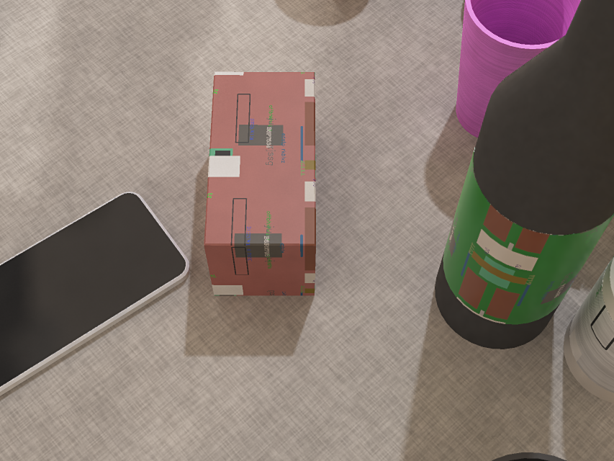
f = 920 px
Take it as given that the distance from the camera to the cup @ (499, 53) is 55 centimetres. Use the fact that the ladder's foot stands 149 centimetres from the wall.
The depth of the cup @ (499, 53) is 55 centimetres.
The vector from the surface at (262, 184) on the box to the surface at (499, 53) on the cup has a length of 16 centimetres.
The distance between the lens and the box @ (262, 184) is 54 centimetres.
